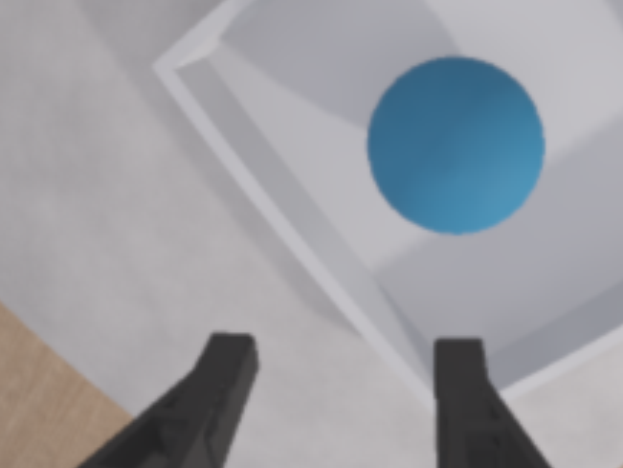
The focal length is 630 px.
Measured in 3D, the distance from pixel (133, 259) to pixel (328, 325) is 11 centimetres.
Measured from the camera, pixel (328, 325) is 32 centimetres away.
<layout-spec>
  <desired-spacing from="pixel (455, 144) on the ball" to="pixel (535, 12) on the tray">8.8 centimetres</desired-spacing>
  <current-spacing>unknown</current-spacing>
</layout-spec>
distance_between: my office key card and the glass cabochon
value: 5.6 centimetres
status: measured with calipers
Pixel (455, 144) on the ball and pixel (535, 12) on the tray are 8.2 centimetres apart.
